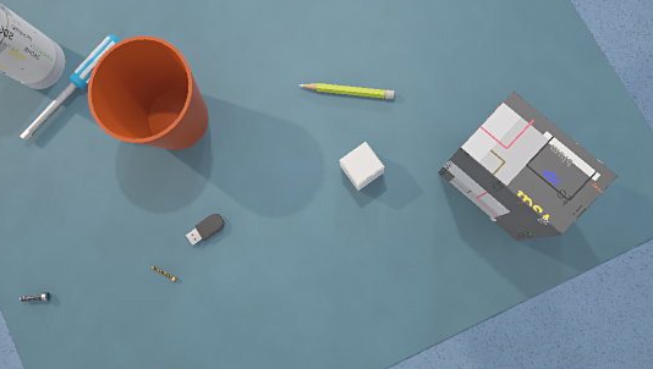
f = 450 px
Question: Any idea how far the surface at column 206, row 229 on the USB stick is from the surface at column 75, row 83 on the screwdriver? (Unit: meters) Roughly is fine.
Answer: roughly 0.2 metres

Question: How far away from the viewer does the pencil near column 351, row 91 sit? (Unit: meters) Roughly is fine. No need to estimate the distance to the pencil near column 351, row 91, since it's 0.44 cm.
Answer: That 0.44 cm doesn't fit this picture. I'd estimate 0.44 metres.

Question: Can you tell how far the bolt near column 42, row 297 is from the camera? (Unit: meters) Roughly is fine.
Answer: roughly 0.42 metres

